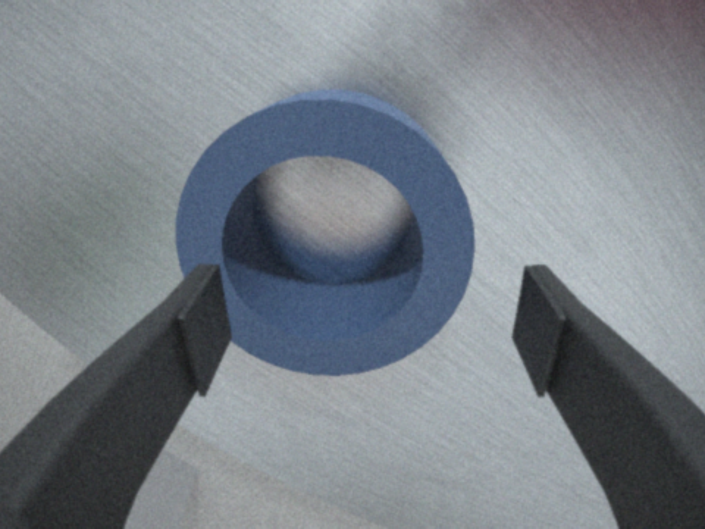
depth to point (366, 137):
14.2 cm.
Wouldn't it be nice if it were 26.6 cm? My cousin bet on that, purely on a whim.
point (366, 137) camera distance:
14.2 cm.
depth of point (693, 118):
17 cm.
